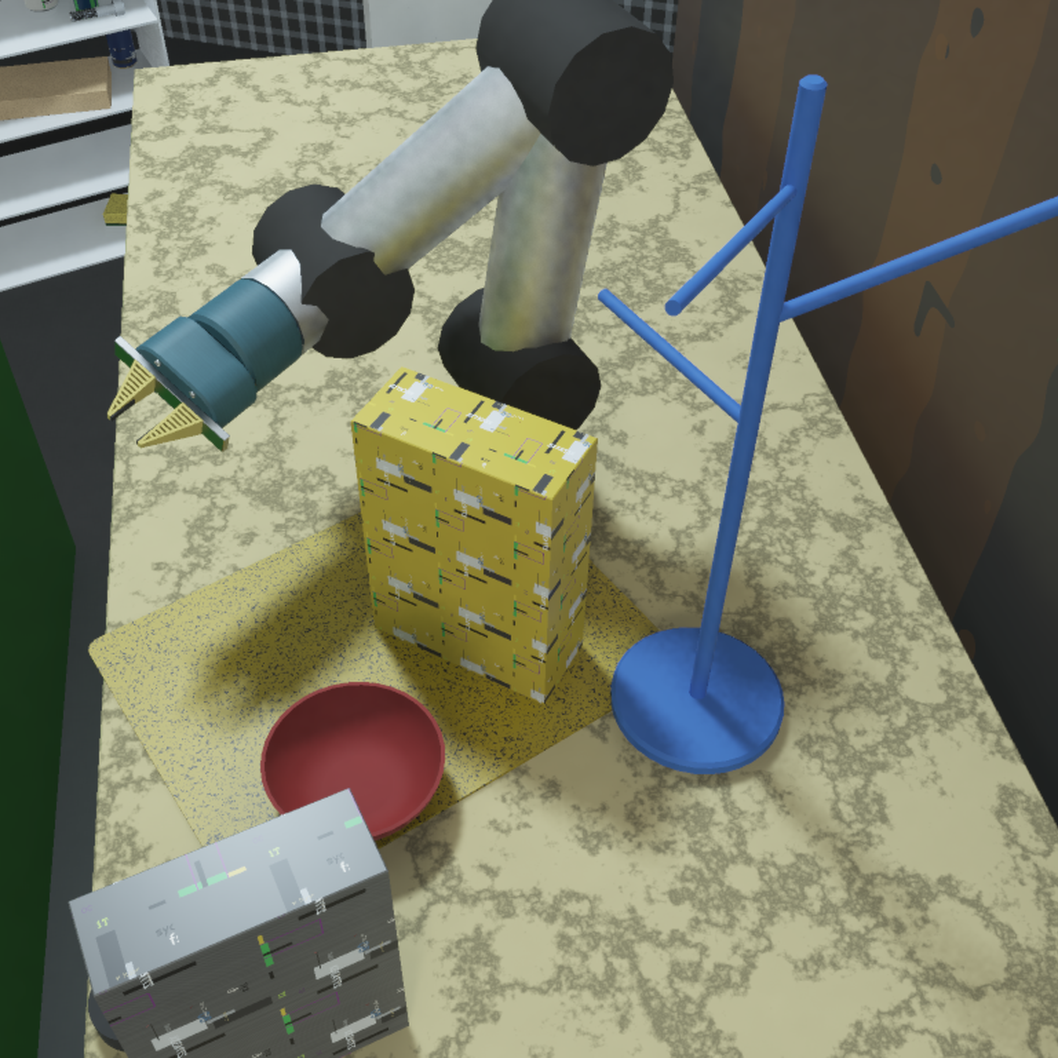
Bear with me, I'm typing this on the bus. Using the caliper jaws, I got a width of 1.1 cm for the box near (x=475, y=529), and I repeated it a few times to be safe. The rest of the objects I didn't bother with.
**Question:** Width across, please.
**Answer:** It looks closer to 17.7 cm, so I'd double-check that 1.1 cm.

